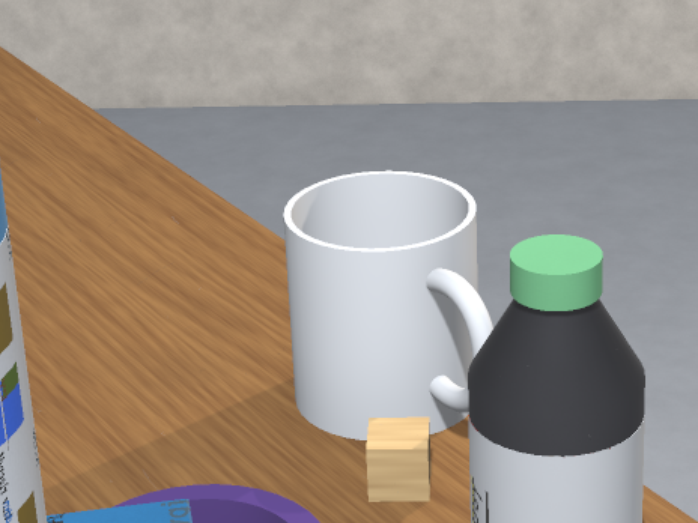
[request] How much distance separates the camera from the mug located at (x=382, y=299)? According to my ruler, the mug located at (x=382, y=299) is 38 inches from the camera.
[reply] The distance from the camera to the mug located at (x=382, y=299) is 38 inches.
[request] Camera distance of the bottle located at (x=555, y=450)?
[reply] The depth at the bottle located at (x=555, y=450) is 30.9 inches.
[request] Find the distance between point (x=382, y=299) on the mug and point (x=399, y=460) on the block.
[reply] The straight-line distance between point (x=382, y=299) on the mug and point (x=399, y=460) on the block is 3.1 inches.
